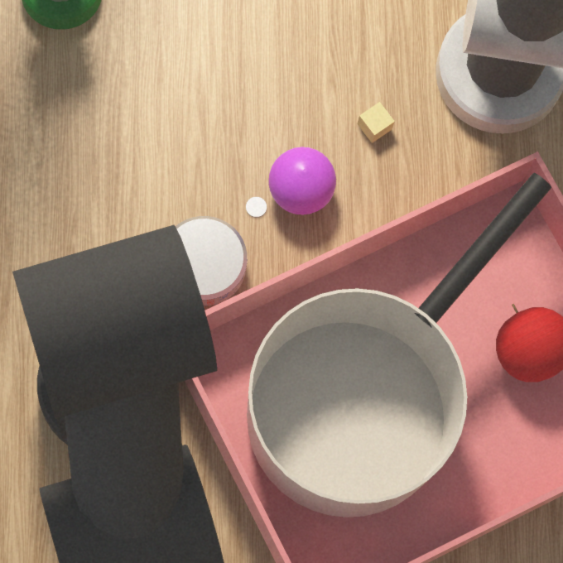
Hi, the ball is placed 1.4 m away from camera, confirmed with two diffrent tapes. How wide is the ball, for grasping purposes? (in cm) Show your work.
Depth = 140.0 cm (given)
Opposite edges: (279, 204), (325, 157)
Size in pixels = √((325 - 279)² + (204 - 157)²) = 66 px
Focal length ≈ 1940 px
Actual size = depth × size in pixels / focal length = 140.0 × 66 / 1940 = 4.8 cm
